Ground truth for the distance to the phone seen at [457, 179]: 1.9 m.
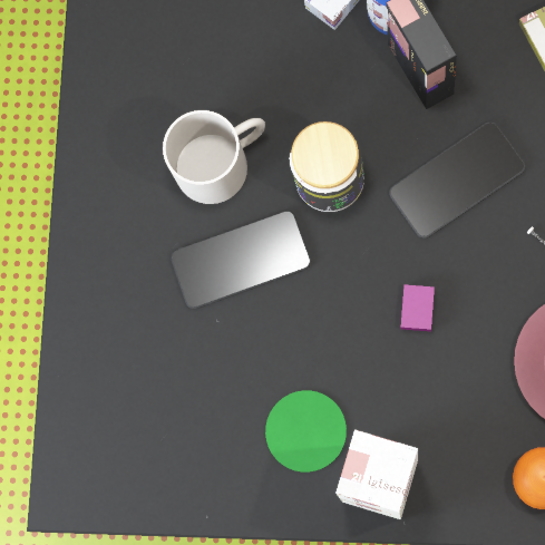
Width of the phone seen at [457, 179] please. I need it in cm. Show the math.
Distance = 190.0 cm (as stated)
Endpoints: (440, 154), (474, 205)
Apparent size = √((474 - 440)² + (205 - 154)²) = 61 px
Focal length ≈ 1930 px
Actual size = distance · apparent size / focal length = 190.0 · 61 / 1930 = 6.0 cm
